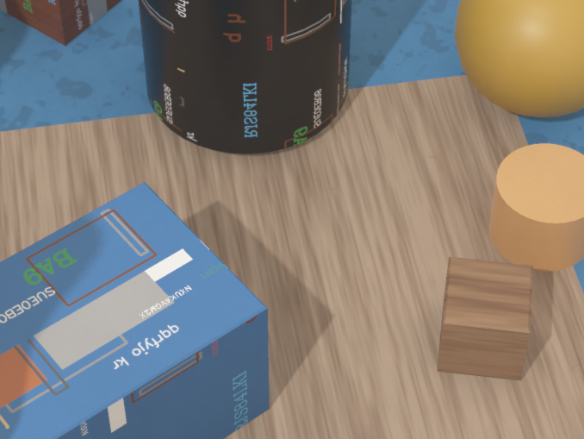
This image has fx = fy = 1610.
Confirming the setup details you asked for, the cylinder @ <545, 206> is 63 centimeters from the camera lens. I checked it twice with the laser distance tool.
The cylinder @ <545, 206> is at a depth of 63 centimeters.
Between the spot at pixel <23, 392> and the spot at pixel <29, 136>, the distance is 18.9 centimeters.
